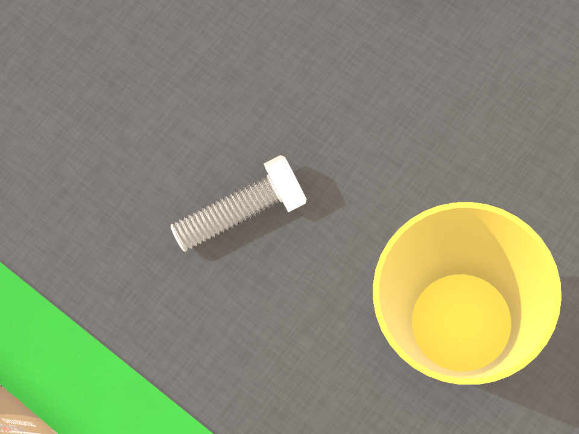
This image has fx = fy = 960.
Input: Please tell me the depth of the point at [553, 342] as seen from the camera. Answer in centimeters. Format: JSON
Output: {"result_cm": 56.6}
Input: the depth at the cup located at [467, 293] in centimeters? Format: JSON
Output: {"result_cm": 57.7}
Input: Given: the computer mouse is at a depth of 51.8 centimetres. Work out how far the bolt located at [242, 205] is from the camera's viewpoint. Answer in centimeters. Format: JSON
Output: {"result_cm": 59.2}
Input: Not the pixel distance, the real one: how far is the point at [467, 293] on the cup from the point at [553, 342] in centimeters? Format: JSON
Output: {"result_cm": 5.8}
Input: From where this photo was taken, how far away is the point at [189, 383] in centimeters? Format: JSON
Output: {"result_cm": 59.2}
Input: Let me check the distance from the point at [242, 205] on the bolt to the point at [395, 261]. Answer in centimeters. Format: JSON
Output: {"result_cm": 12.5}
